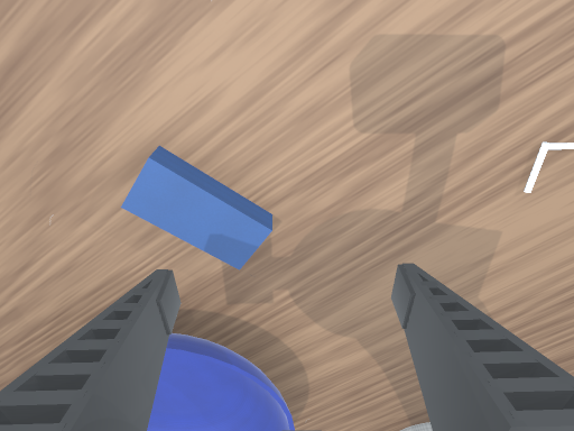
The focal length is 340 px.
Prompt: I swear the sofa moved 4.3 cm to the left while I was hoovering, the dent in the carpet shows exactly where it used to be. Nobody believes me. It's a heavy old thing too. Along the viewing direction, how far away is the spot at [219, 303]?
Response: About 20.2 cm from the camera.

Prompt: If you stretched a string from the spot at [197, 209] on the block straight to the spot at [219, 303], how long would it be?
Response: Around 7.3 cm, point to point.

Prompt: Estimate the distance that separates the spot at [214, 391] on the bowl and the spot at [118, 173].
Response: Estimated: 16.3 cm.

